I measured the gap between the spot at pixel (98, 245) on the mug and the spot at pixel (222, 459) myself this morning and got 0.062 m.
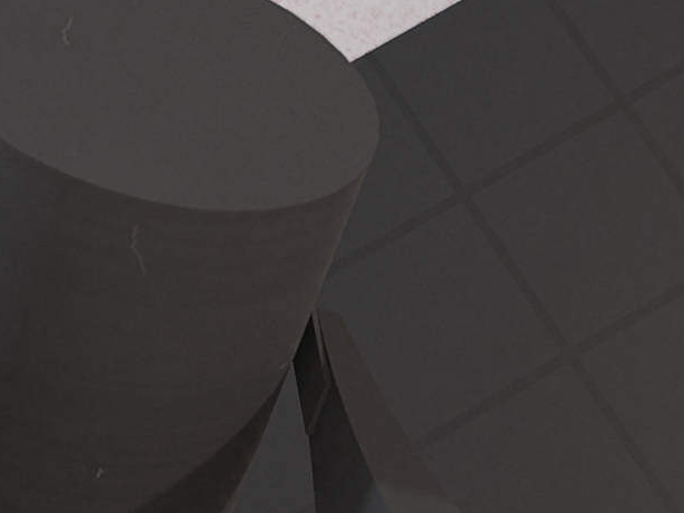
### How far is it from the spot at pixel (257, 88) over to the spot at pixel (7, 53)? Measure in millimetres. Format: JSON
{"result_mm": 45}

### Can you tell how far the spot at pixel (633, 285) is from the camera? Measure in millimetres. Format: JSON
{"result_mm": 526}

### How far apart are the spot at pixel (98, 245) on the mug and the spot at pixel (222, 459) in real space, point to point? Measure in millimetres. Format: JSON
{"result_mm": 62}

